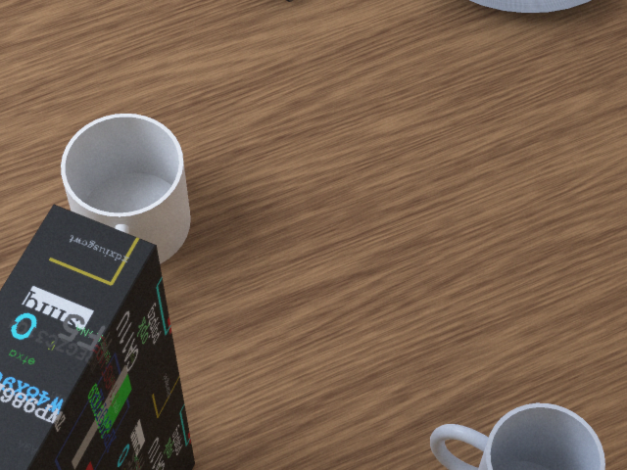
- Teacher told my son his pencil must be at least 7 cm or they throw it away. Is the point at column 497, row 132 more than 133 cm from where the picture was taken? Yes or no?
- no
